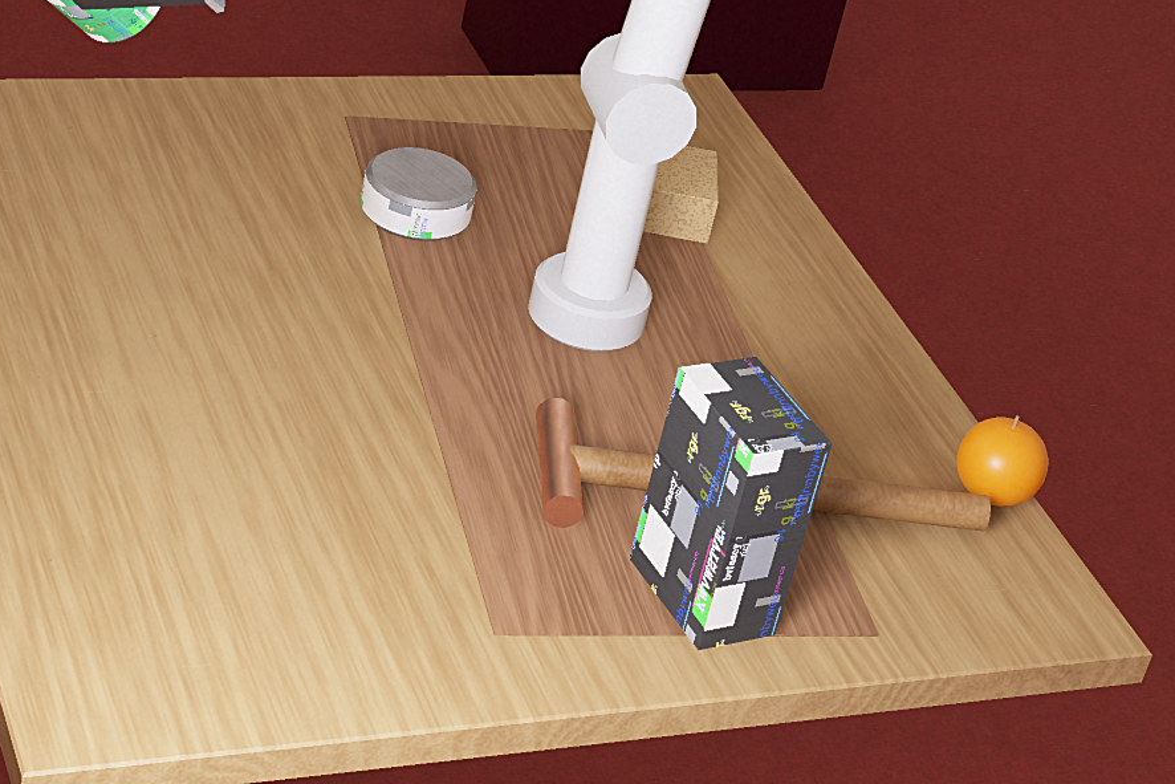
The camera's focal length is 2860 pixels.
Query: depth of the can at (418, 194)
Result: Around 214 cm
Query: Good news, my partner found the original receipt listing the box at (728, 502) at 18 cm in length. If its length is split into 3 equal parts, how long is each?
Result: 6 cm
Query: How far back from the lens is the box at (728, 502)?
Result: Around 175 cm
